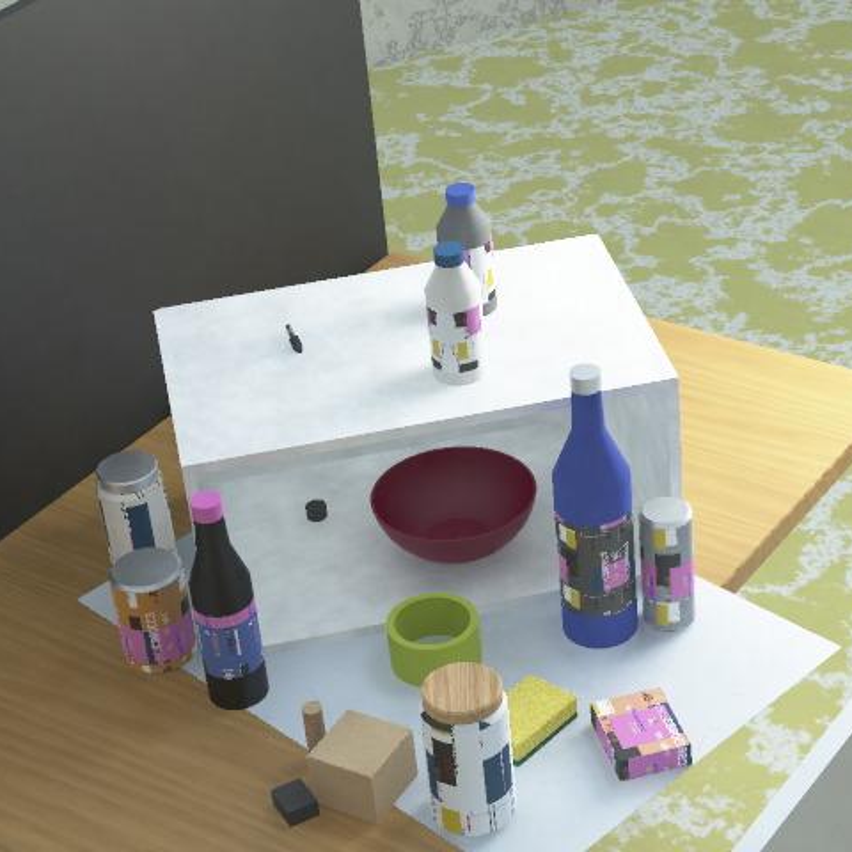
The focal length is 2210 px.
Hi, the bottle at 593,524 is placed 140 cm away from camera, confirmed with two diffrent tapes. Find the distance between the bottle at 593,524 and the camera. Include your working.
Depth = 140.0 cm (as stated)
Answer: 140.0 cm
